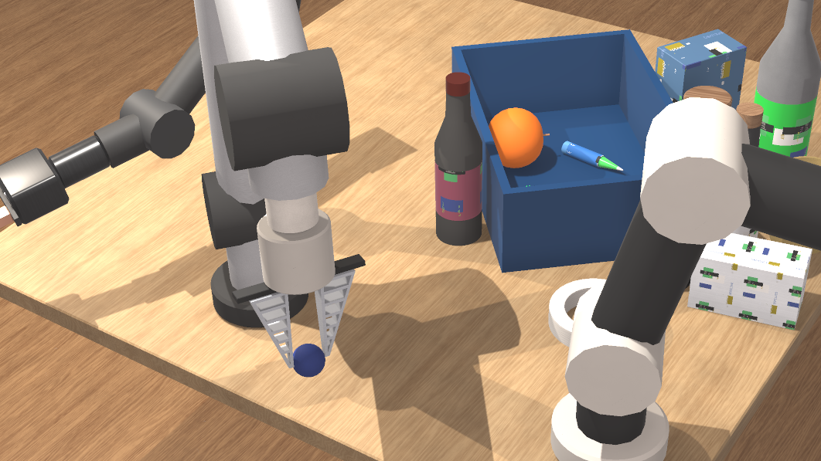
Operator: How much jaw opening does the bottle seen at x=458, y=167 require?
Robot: 0.06 m
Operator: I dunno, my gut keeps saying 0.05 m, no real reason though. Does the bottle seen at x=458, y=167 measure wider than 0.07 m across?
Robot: no
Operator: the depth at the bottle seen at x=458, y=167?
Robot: 1.67 m
